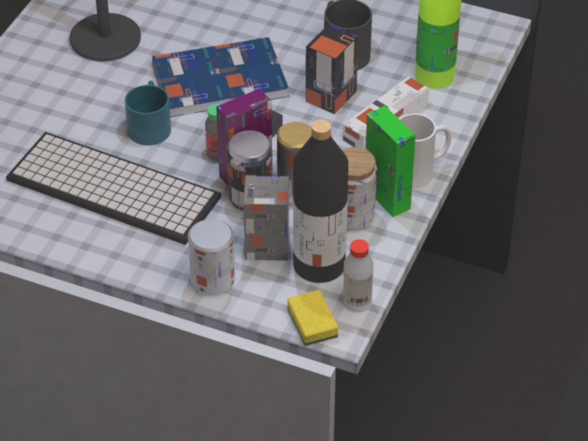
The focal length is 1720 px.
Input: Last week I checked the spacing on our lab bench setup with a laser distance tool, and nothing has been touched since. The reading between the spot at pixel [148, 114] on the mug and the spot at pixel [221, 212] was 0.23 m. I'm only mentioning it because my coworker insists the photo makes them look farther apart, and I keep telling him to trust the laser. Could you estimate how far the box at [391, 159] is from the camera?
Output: 2.9 m
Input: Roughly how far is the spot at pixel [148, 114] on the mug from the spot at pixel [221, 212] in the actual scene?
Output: 0.23 m
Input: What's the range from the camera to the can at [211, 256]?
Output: 2.79 m
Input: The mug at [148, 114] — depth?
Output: 3.06 m
